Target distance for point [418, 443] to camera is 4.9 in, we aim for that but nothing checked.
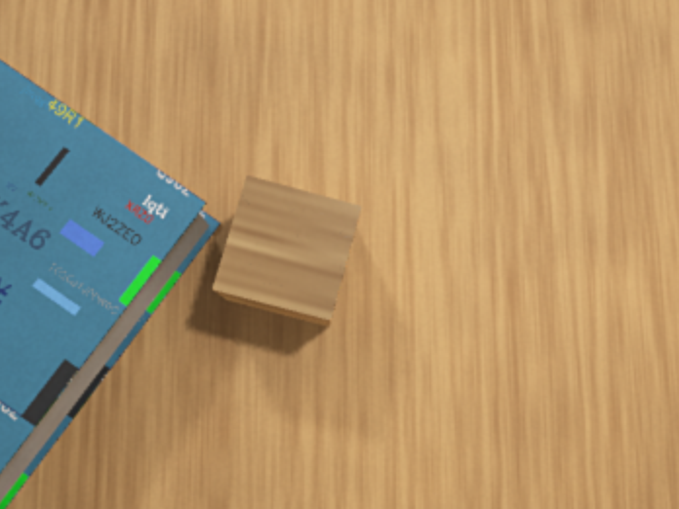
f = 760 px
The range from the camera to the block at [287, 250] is 5.9 in.
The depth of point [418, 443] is 6.7 in.
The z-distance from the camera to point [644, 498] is 6.6 in.
